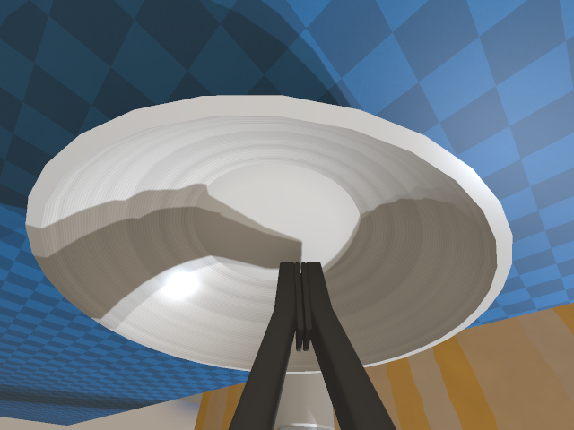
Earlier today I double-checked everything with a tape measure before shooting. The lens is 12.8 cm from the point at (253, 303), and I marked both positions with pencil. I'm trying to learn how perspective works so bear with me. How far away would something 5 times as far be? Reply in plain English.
That would be 64 cm.

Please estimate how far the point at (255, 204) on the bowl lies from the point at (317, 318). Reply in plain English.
It comes to 4.7 cm.

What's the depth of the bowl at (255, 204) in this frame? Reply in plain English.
It's 9.3 cm away.

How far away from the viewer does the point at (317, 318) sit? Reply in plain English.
The depth is 8.4 cm.

